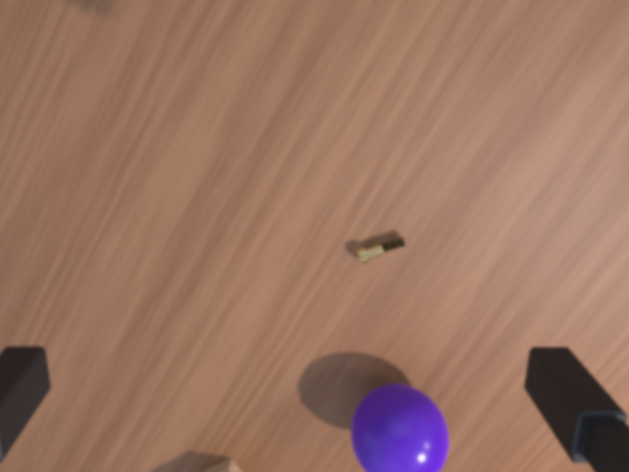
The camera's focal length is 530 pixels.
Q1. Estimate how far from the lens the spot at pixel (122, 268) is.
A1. 29.1 centimeters

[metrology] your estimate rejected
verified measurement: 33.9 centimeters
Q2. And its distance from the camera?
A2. 33.9 centimeters

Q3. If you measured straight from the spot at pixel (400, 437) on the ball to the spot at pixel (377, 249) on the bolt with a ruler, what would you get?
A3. 11 centimeters

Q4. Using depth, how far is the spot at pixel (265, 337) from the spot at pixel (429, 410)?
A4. 11.2 centimeters

